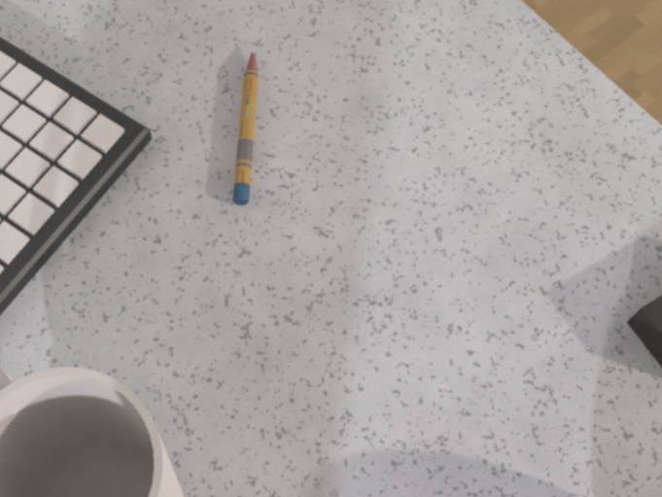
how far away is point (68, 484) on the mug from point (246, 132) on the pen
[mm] 198 mm
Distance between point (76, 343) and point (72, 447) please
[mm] 54 mm
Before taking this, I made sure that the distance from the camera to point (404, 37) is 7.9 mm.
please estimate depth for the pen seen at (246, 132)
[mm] 515 mm
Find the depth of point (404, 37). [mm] I think there's been a mix-up: it looks like 556 mm, not 7.9 mm.
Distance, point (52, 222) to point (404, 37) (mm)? 224 mm
